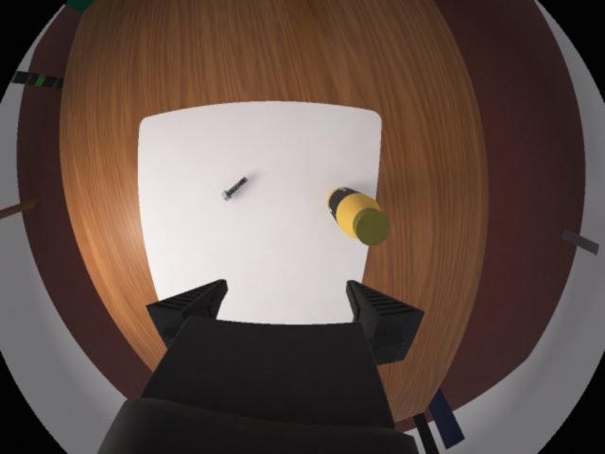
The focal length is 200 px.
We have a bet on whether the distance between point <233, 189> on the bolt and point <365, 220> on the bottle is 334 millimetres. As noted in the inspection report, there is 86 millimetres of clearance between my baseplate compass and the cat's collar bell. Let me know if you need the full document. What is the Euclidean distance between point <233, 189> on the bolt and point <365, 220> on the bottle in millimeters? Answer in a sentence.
The Euclidean distance from point <233, 189> on the bolt to point <365, 220> on the bottle measures 190 millimetres.
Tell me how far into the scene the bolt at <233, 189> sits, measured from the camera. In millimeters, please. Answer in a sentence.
The camera sees the bolt at <233, 189> at a depth of 268 millimetres.
